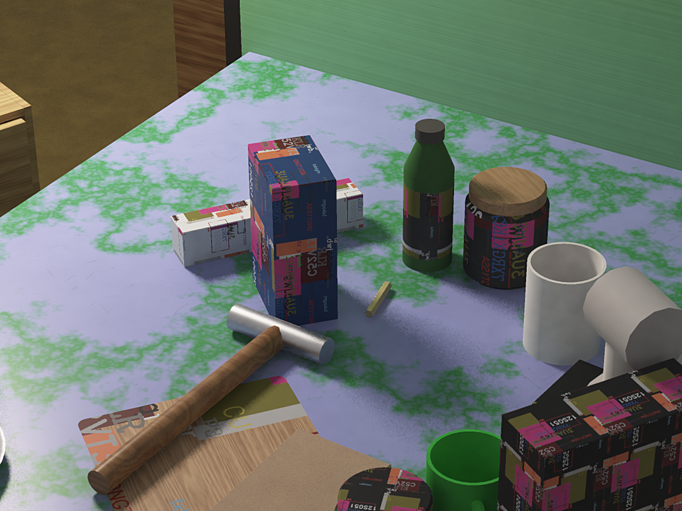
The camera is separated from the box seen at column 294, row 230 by 5.9 ft.
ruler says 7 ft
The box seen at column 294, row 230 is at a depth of 7 ft.
